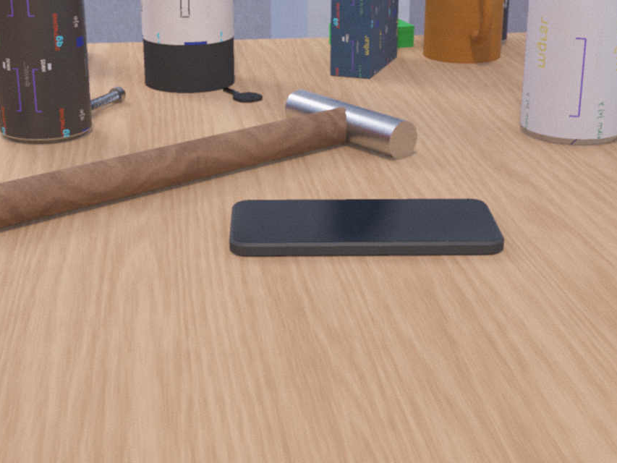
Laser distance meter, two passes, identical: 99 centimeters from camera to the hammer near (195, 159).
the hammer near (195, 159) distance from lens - 99 centimeters
